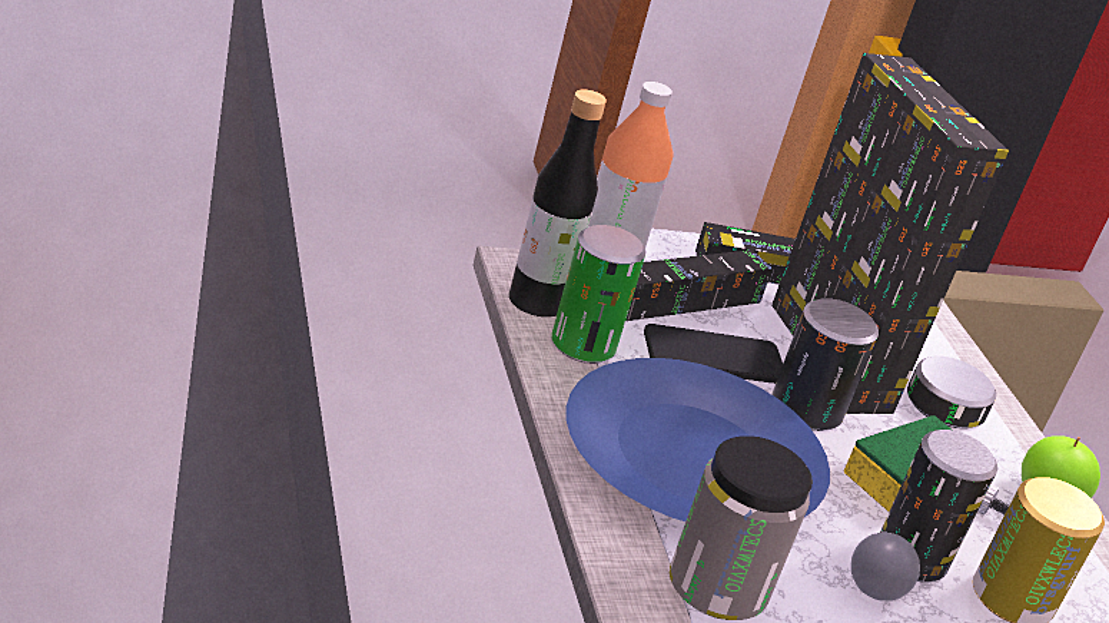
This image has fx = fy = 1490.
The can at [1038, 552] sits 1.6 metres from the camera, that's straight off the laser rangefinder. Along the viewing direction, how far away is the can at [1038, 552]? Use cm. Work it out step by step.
Distance = 160.0 cm (as stated)
No estimate is needed, so the answer is 160.0 cm.
